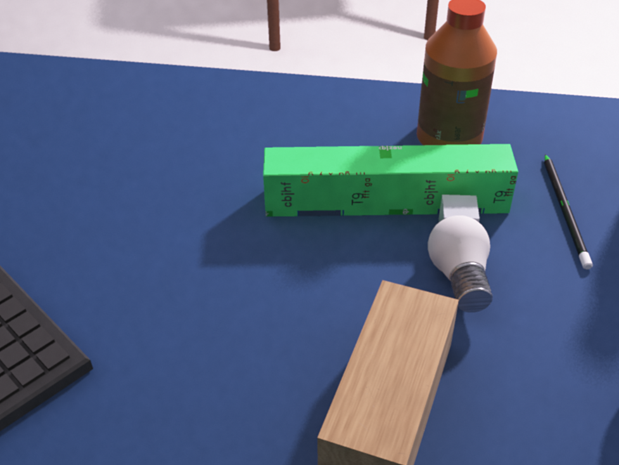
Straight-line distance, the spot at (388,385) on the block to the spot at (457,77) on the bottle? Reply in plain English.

Roughly 289 mm.

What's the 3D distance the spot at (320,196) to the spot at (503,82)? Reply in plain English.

~1343 mm

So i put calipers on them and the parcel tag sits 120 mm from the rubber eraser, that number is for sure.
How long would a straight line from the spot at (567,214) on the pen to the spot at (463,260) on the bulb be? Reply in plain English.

I'd say 127 mm.

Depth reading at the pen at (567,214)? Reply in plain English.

Its depth is about 662 mm.

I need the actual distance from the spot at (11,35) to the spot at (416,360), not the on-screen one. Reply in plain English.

roughly 1843 mm

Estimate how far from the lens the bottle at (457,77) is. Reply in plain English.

The depth is 673 mm.

